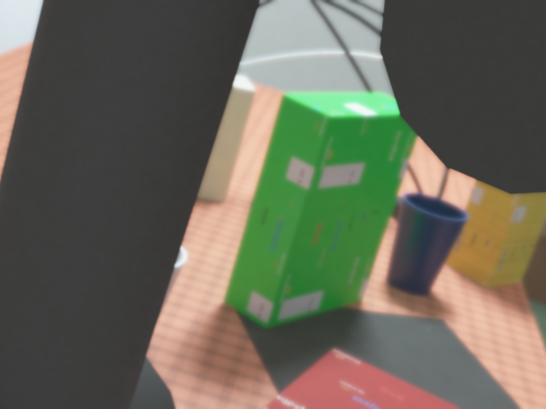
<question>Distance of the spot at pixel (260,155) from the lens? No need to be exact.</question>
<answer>~146 cm</answer>
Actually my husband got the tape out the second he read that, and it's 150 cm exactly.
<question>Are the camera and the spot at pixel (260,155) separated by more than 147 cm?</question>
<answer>yep</answer>
